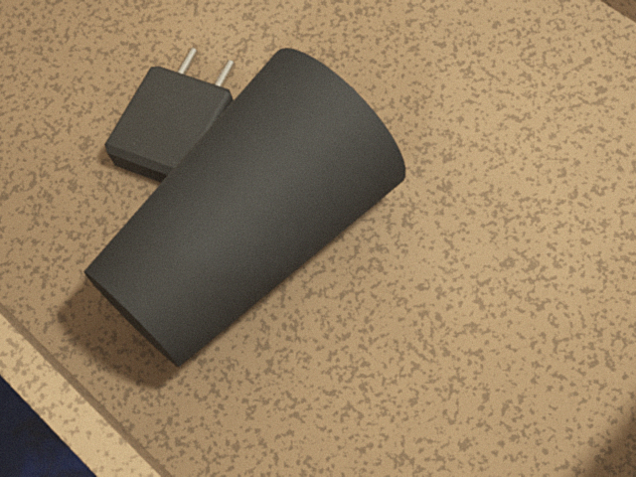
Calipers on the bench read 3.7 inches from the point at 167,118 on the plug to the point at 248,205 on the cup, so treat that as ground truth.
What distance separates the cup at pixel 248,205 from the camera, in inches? 14.9
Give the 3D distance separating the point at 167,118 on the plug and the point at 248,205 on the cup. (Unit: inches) 3.7
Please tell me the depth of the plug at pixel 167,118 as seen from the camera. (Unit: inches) 17.9
